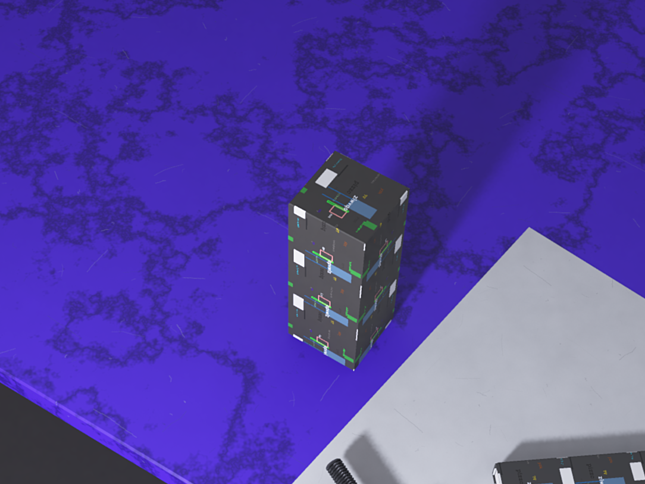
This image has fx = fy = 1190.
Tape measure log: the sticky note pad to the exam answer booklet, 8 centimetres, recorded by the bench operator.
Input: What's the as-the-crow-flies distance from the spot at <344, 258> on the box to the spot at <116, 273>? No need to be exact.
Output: It comes to 29 centimetres.
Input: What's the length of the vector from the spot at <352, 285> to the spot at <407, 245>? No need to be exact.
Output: ~20 centimetres
